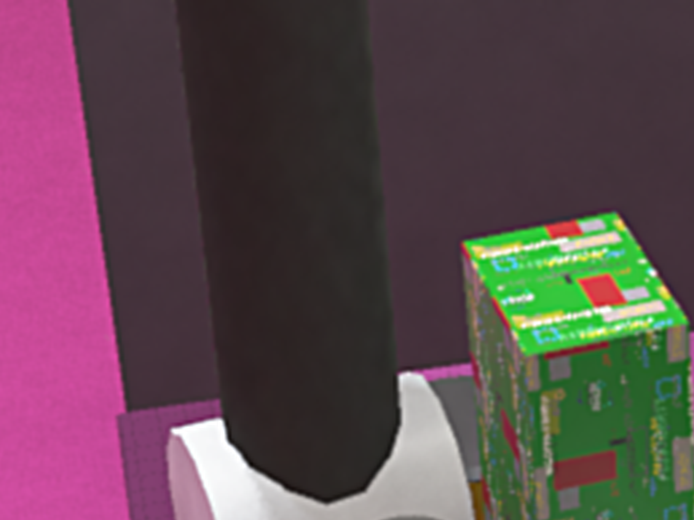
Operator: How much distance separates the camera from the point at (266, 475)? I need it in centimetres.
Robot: 132 centimeters
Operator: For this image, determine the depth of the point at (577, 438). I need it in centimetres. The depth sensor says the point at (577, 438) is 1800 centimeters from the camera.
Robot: It looks closer to 138 centimeters, so I'd double-check that 1800 centimeters.
